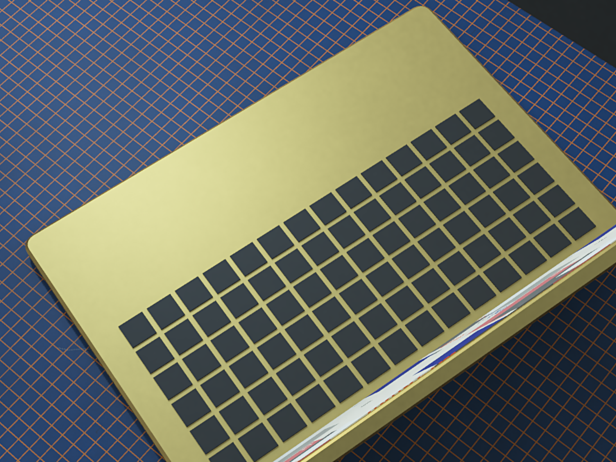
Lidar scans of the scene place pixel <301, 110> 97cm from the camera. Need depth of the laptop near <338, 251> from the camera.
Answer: approximately 91.1cm
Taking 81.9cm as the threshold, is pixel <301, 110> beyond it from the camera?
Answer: yep
